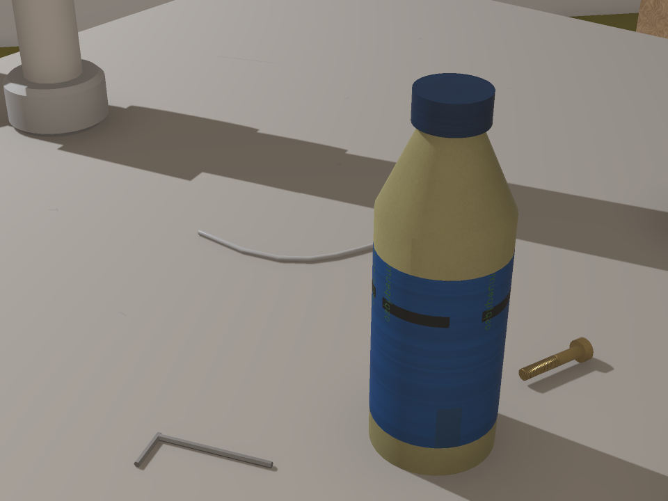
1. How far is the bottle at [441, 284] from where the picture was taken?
39.1cm
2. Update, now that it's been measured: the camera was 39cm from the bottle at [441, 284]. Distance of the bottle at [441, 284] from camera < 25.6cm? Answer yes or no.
no
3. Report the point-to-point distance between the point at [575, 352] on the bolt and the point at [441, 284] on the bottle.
13.7cm
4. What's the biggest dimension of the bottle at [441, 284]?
16.5cm
